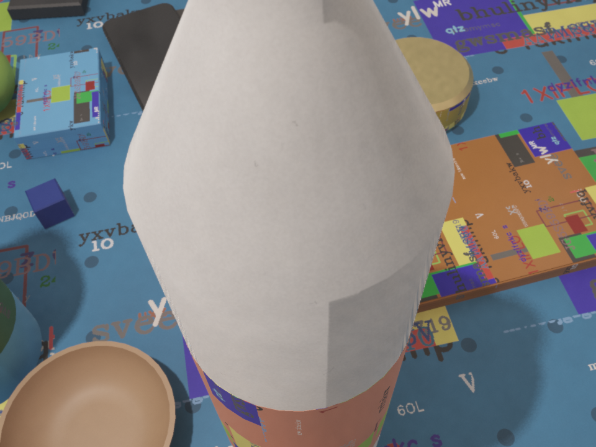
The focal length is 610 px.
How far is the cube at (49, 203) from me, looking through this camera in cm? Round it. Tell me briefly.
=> Somewhere near 42 cm.
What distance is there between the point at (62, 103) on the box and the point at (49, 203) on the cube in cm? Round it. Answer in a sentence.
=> I get 9 cm.
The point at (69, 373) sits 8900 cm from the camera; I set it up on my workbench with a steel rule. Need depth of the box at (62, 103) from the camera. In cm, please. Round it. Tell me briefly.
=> Looks like 47 cm.
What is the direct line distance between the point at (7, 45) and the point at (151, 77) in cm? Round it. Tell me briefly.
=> Roughly 15 cm in a straight line.
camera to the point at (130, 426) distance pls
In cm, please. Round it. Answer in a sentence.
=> That's 35 cm.
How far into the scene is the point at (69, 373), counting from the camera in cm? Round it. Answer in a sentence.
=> It looks closer to 36 cm, so I'd double-check that 8900 cm.
